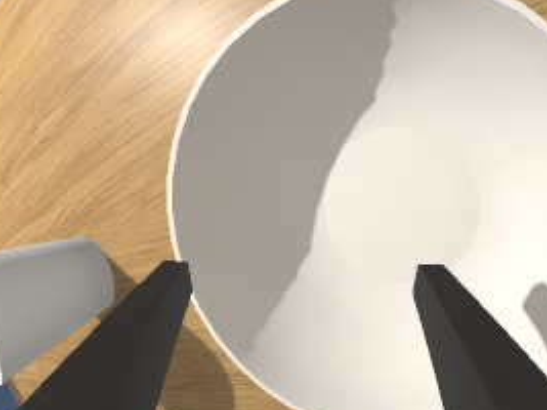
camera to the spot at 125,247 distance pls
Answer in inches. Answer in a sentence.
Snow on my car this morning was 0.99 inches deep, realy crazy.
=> The camera sees the spot at 125,247 at a depth of 10.1 inches.
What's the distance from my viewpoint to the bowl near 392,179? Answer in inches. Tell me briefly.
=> The camera depth at the bowl near 392,179 is 6.3 inches.
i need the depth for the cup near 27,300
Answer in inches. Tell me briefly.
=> The camera depth at the cup near 27,300 is 7.9 inches.
